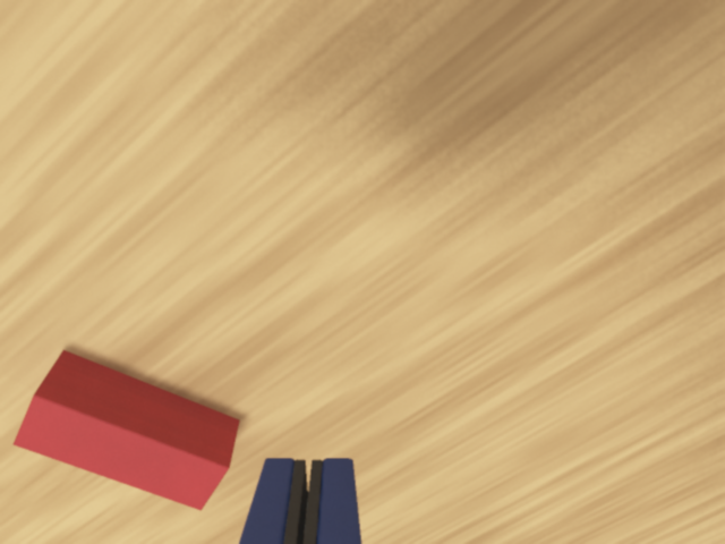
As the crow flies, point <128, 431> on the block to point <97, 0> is 146 mm.
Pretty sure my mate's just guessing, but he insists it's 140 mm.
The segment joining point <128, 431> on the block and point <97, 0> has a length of 146 mm.
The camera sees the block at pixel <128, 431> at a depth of 228 mm.
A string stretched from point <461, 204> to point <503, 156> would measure 21 mm.
